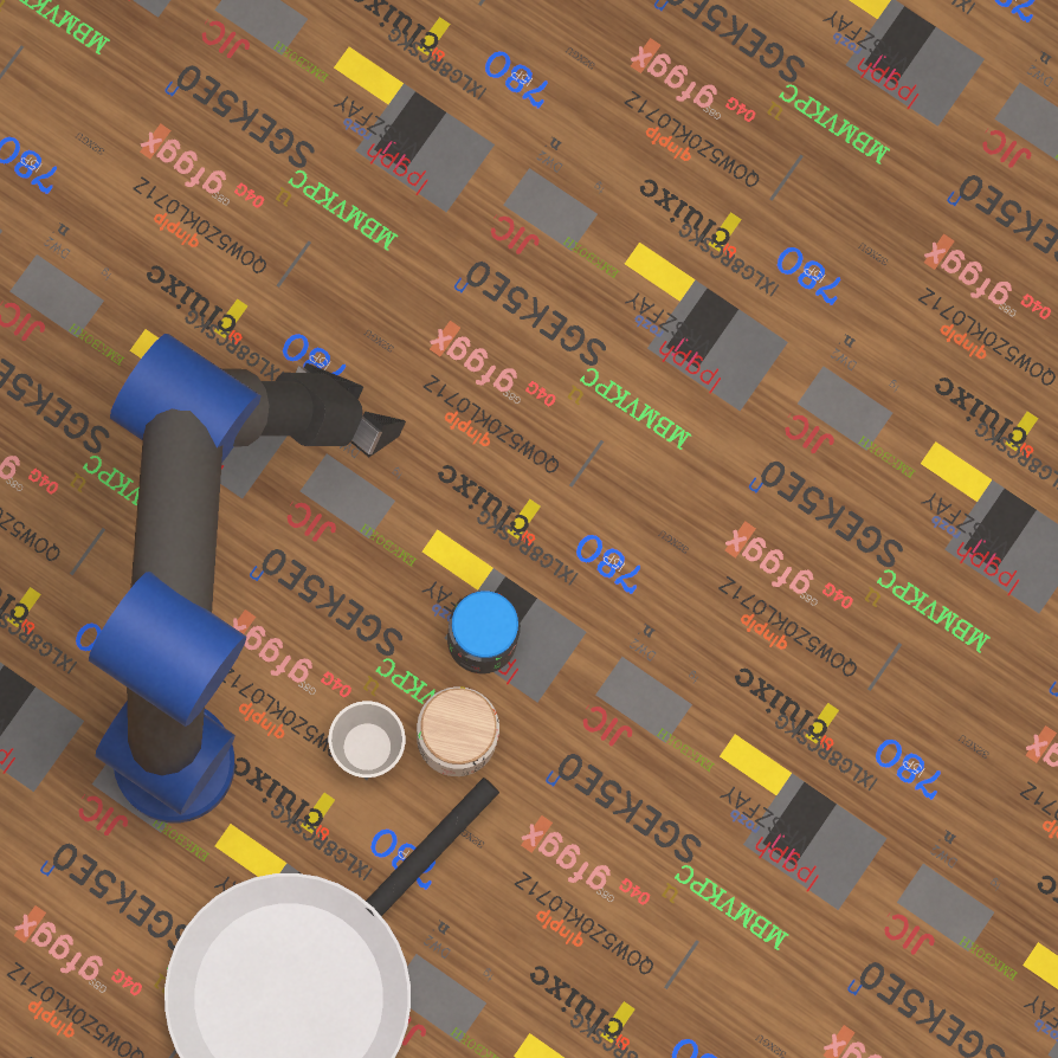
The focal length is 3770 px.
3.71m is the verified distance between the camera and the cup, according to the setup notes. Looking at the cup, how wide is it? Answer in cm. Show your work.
Distance from the camera ≈ 371.0 cm (your figure)
Opposite edges: (329, 739), (404, 739)
Size in the image = 404 - 329 = 75 px
Real size = distance from the camera × size in the image / focal length = 371.0 × 75 / 3770 = 7.4 cm
